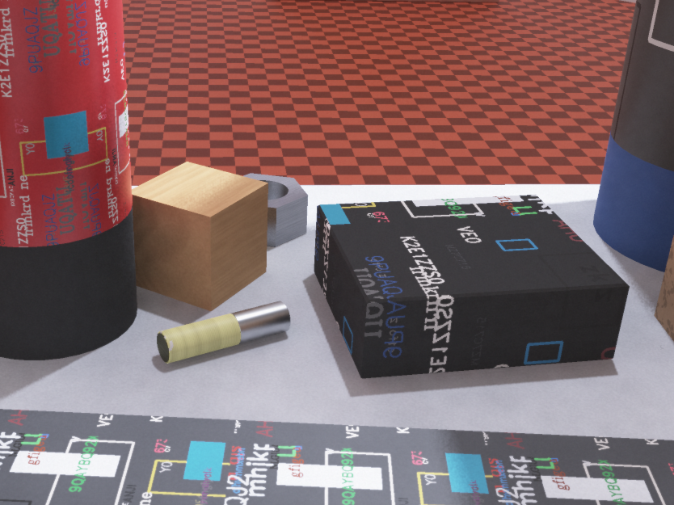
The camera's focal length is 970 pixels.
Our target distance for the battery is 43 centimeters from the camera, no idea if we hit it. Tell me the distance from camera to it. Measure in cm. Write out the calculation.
True size: about 4.5 cm
Opposite edges: (158, 348), (289, 314)
Apparent size = sqrt((289 - 158)^2 + (348 - 314)^2) = 135 px
Distance = focal length * true size / apparent size = 970 * 4.5 / 135 = 32.3 cm
